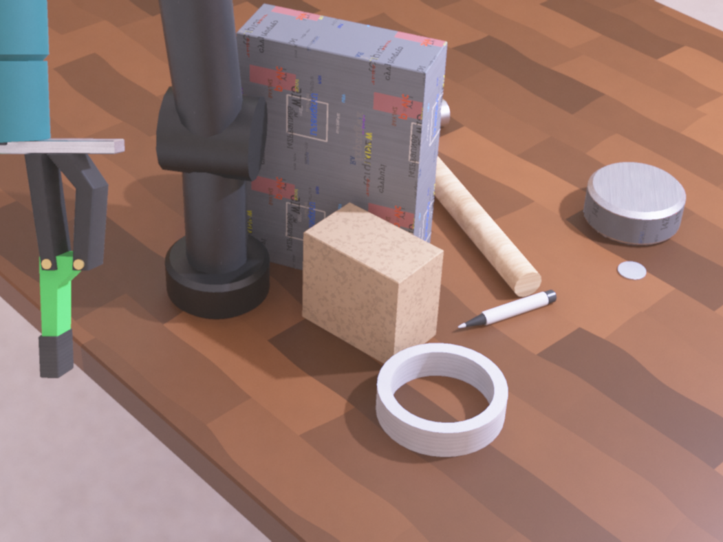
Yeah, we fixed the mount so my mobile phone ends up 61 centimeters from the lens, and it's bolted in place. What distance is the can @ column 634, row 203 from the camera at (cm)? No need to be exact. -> Approximately 116 centimeters.
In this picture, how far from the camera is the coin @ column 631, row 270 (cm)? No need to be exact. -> Approximately 114 centimeters.
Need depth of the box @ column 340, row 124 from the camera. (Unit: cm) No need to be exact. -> Approximately 103 centimeters.
